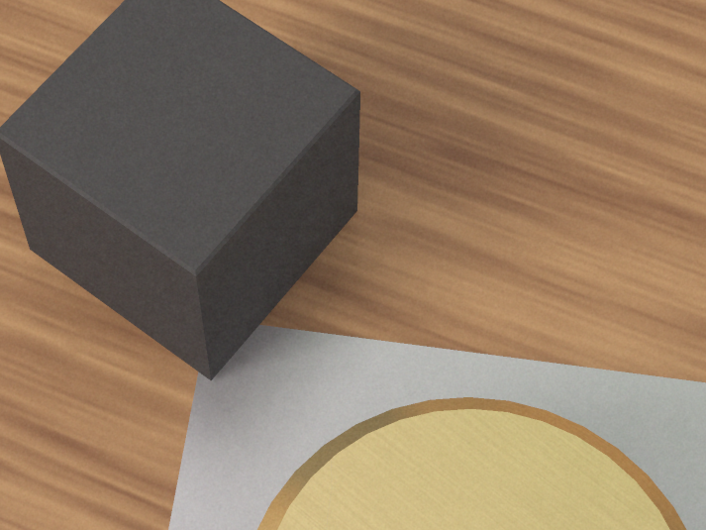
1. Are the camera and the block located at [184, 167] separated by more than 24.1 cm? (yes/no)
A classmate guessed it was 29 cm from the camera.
yes
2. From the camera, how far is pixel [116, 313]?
39.7 cm
